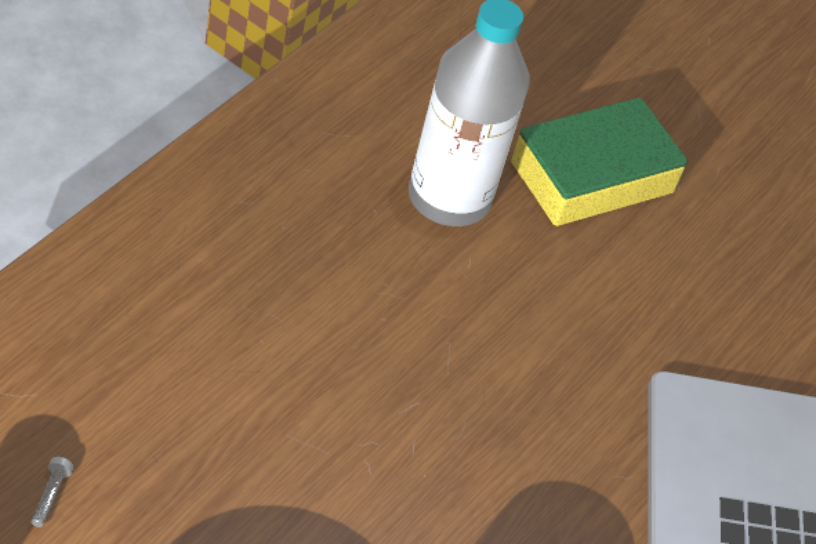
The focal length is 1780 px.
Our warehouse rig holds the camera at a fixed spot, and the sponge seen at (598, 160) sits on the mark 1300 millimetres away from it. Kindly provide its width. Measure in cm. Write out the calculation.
Depth = 130.0 cm (as stated)
Edge pixels: (585, 112), (613, 209)
Apparent span = √((613 − 585)² + (209 − 112)²) = 101 px
Actual span = depth × apparent span / focal length = 130.0 × 101 / 1780 = 7.4 cm
